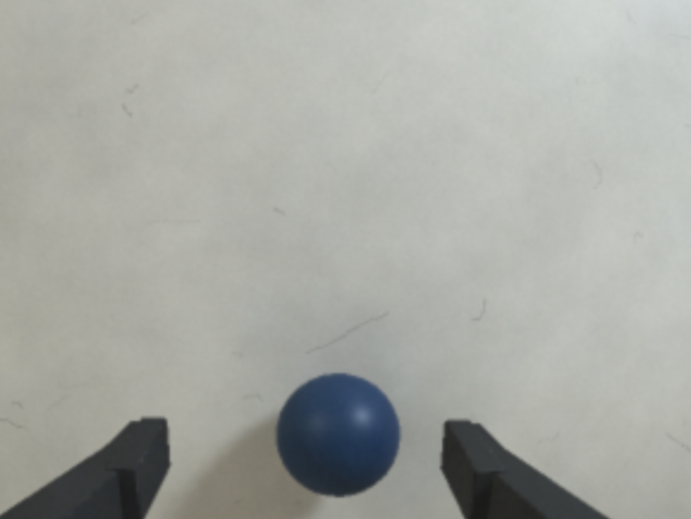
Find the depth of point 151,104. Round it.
19 cm

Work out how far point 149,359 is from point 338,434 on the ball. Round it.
7 cm

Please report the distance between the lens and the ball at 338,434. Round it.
17 cm

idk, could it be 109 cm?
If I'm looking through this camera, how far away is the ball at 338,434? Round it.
17 cm

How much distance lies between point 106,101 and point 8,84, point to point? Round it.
4 cm

